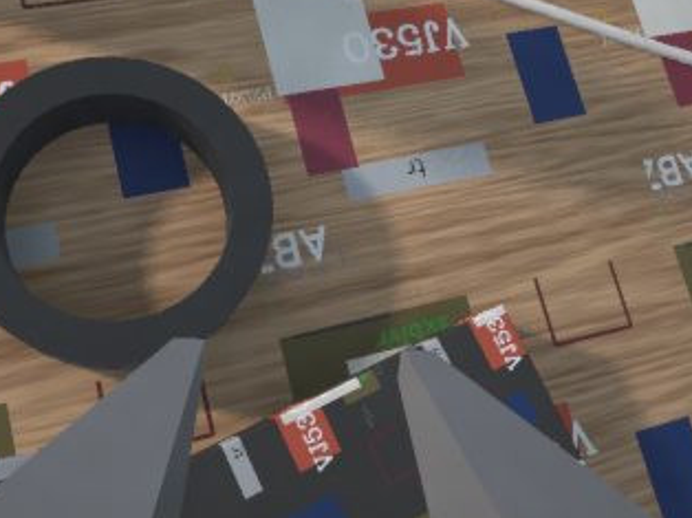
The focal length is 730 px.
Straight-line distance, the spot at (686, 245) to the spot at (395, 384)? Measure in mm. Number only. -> 148
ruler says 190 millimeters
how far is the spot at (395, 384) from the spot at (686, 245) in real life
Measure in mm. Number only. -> 190
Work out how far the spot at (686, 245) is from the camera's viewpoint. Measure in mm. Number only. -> 397
